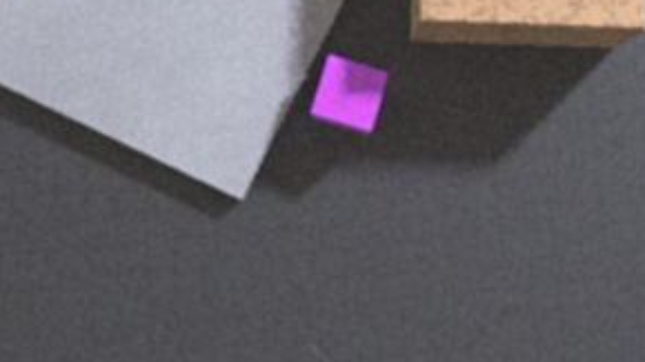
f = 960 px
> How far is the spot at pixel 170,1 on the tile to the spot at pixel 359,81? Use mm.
73 millimetres.
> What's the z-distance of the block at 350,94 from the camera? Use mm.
330 millimetres.
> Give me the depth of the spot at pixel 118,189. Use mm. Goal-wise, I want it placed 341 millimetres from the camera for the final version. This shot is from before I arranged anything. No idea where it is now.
349 millimetres.
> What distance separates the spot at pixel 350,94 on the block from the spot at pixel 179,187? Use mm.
70 millimetres.
